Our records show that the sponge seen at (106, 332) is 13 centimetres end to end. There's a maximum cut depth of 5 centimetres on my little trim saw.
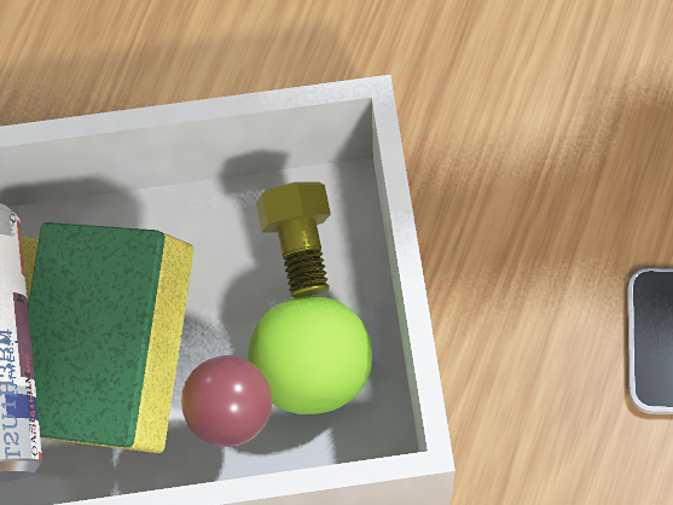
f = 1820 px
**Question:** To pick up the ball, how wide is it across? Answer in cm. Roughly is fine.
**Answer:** 5 centimetres.

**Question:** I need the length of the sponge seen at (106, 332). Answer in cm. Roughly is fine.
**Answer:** 13 centimetres.

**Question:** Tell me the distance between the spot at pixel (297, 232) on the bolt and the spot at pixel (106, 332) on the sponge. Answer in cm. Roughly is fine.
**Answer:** 13 centimetres.

